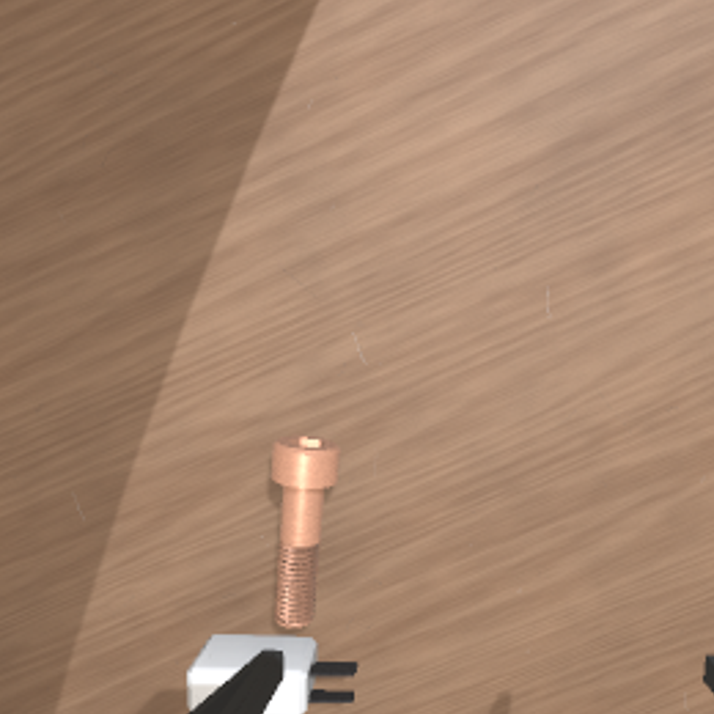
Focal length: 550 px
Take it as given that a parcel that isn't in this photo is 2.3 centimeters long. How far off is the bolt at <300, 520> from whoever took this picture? 20.8 centimeters
